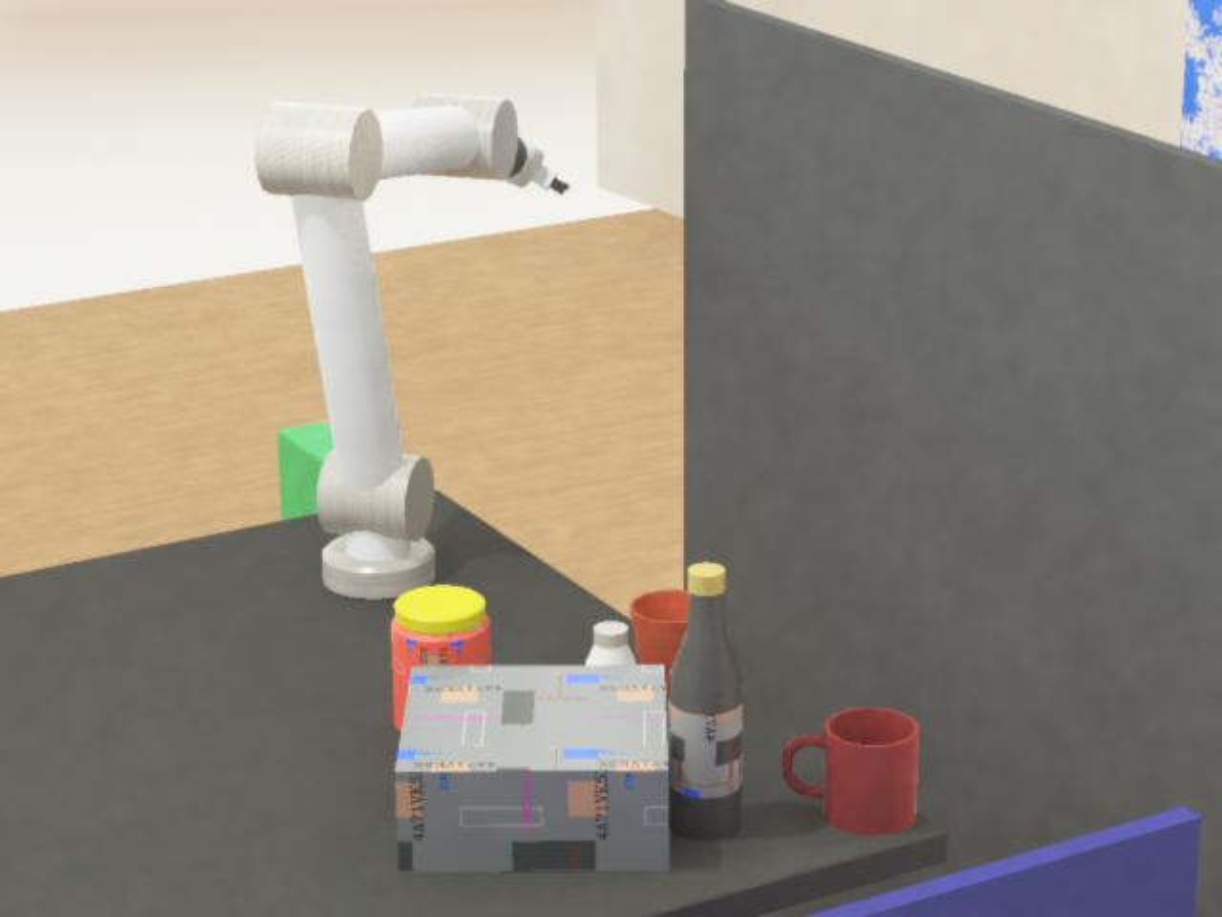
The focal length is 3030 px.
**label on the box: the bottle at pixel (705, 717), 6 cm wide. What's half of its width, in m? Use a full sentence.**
Going by the figure you gave, it's 0.03 meters.

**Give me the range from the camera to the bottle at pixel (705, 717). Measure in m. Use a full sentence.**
The bottle at pixel (705, 717) is at a depth of 2.57 meters.

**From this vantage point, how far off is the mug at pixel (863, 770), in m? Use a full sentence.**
The camera is separated from the mug at pixel (863, 770) by 2.6 meters.

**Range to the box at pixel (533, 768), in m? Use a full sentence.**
Relative to the camera, the box at pixel (533, 768) sits at a depth of 2.53 meters.

